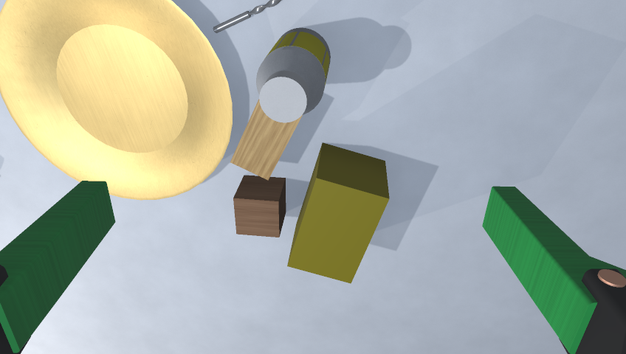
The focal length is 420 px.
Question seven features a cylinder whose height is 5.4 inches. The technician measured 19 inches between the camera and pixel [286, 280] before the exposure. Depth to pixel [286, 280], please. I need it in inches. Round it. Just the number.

19

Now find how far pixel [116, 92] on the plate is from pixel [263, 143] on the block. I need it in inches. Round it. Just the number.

6

